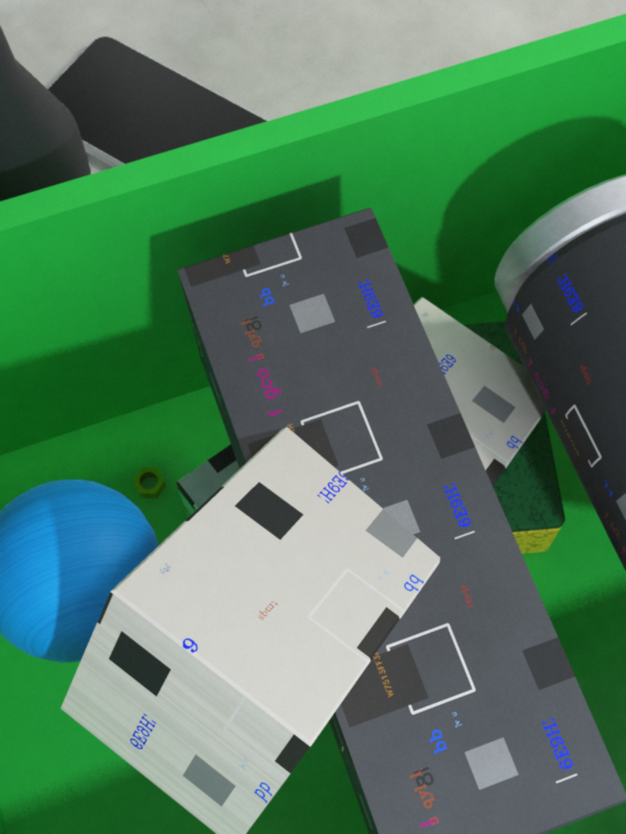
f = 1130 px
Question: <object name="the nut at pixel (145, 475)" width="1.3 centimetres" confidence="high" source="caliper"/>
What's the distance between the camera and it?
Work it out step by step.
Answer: Actual size ≈ 1.3 cm (from the question)
Edges: (137, 489), (161, 476)
Size in the image = √((161 - 137)² + (489 - 476)²) = 27 px
Distance = focal length · actual size / size in the image = 1130 · 1.3 / 27 = 54.4 cm
